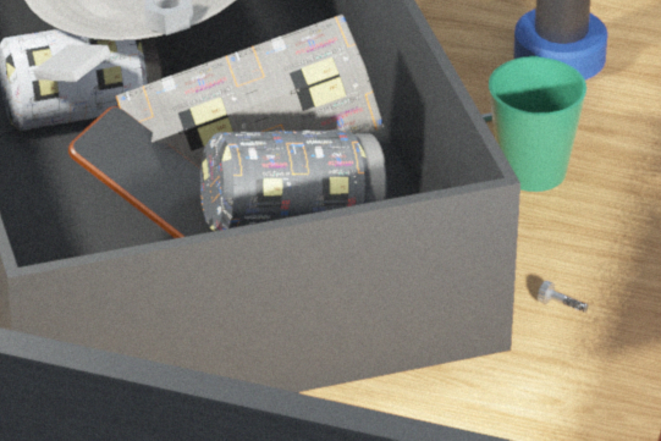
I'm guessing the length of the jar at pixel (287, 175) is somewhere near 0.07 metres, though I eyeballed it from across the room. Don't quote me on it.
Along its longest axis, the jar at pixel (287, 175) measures 0.14 metres.
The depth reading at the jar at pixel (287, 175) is 2.28 metres.
